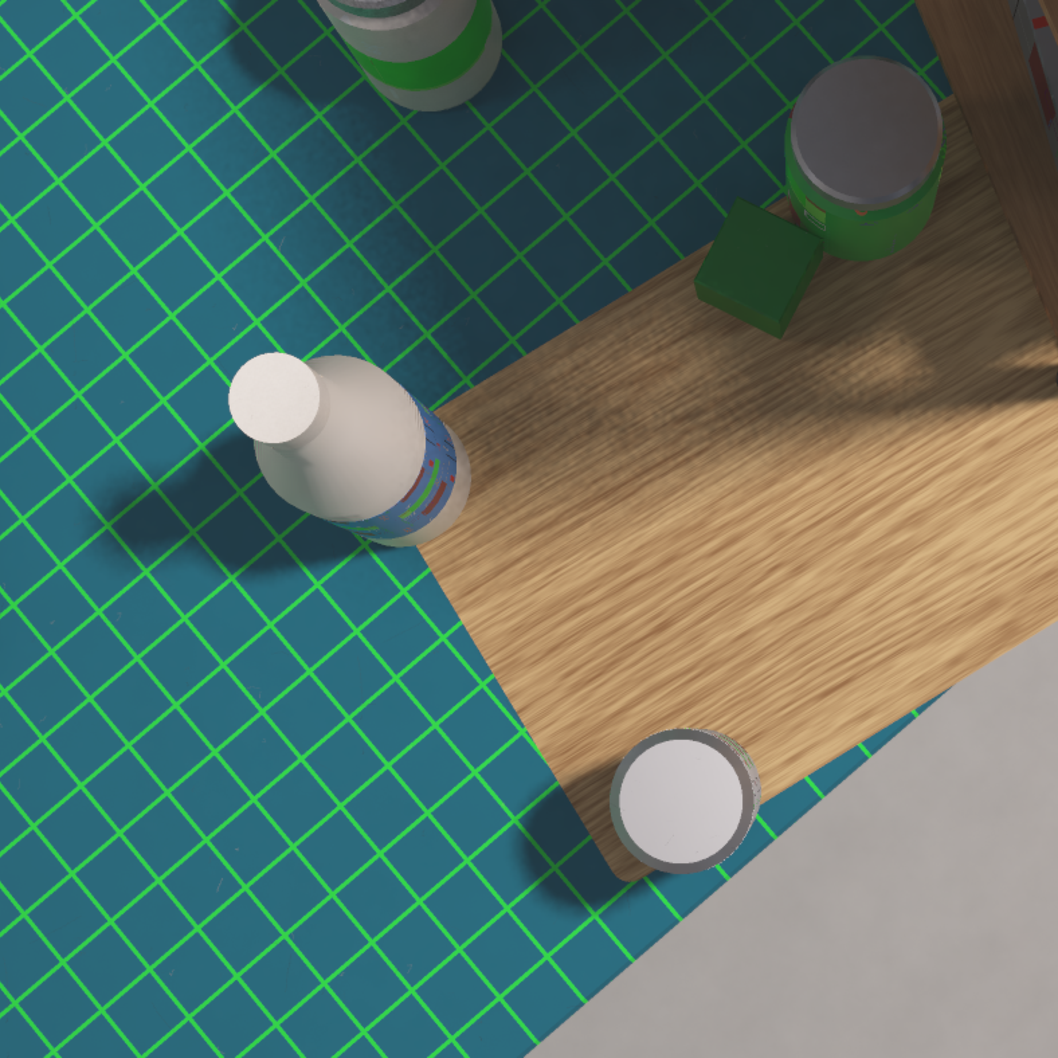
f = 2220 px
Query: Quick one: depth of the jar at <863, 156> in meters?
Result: roughly 0.863m
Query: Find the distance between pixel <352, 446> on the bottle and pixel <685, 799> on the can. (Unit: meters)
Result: roughly 0.175m
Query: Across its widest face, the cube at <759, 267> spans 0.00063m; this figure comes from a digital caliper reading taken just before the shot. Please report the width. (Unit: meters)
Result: I think there's been a mix-up: it looks like 0.042m, not 0.00063m.
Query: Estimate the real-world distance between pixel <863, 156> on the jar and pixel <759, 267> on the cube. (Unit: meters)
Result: roughly 0.08m
